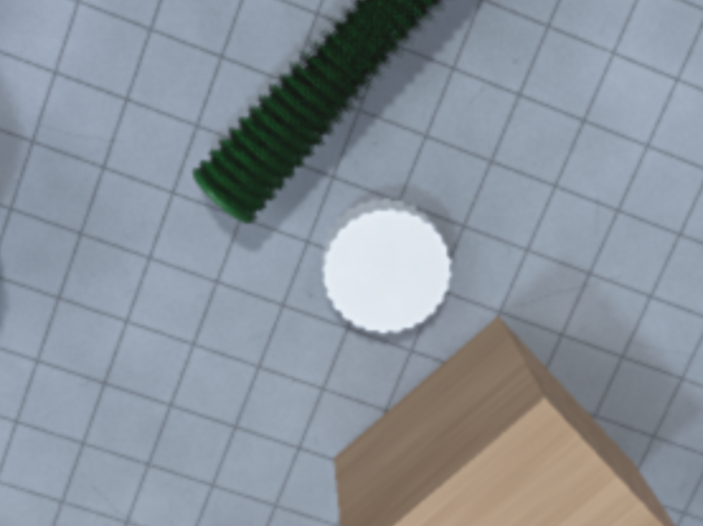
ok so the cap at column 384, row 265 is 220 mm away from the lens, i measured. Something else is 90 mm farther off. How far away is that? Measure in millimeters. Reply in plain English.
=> It works out to 310 mm.
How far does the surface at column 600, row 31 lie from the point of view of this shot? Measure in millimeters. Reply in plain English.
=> Relative to the camera, the surface at column 600, row 31 sits at a depth of 220 mm.
